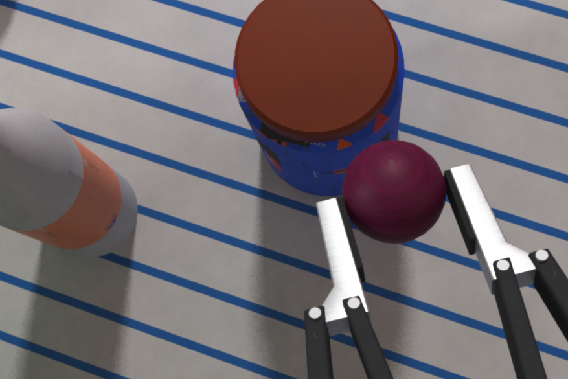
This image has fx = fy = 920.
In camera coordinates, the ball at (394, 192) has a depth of 358 mm.
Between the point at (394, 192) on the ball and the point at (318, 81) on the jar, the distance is 109 mm.
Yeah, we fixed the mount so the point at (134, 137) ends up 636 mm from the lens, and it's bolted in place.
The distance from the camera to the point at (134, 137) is 636 mm.
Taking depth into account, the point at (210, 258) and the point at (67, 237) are 108 mm apart.
